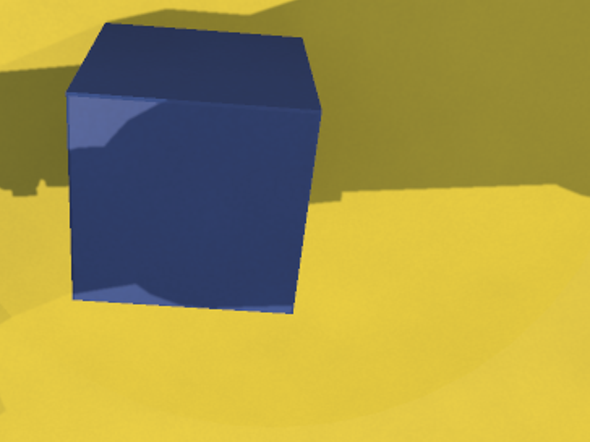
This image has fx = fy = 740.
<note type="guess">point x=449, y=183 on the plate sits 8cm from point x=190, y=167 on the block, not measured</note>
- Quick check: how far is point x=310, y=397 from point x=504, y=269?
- ~5cm
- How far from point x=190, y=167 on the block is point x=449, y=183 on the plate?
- ~6cm
